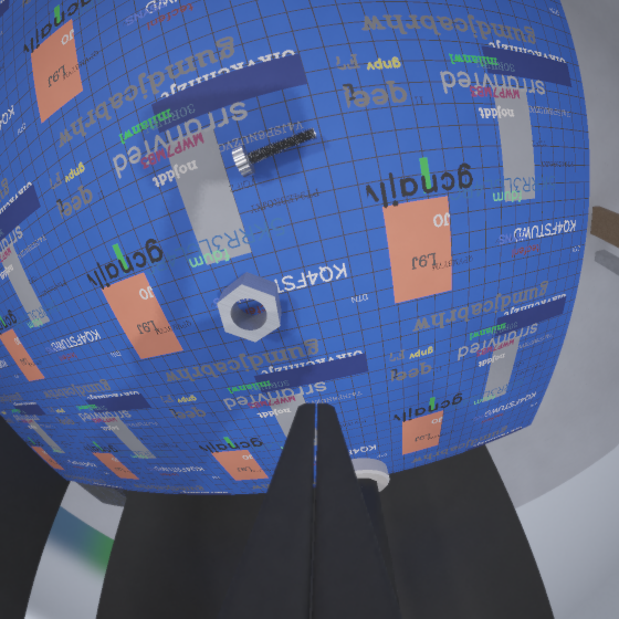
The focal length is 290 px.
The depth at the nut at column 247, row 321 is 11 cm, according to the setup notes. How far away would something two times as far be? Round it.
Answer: 22 cm
